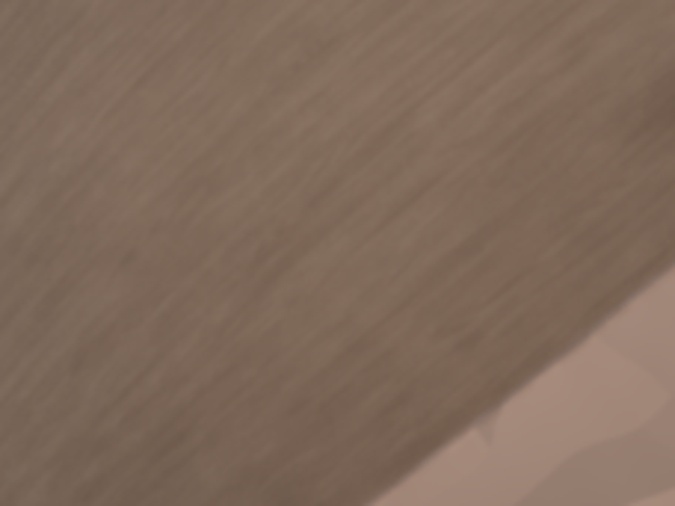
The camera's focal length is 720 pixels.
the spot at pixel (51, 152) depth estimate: 58 in
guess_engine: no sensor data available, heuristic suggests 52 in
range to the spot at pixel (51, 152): 58 in
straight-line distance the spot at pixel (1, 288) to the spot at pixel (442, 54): 42 in
